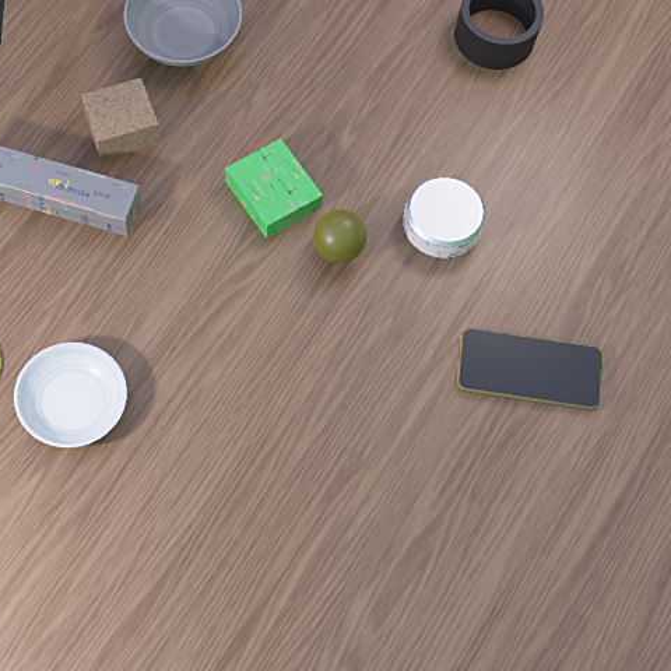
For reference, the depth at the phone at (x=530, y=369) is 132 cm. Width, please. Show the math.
Distance from the camera ≈ 132.0 cm, as given
Endpoints: (526, 400), (535, 337)
Size in the image = √((535 - 526)² + (400 - 337)²) = 64 px
Focal length ≈ 1280 px
Actual size = distance from the camera × size in the image / focal length = 132.0 × 64 / 1280 = 6.6 cm
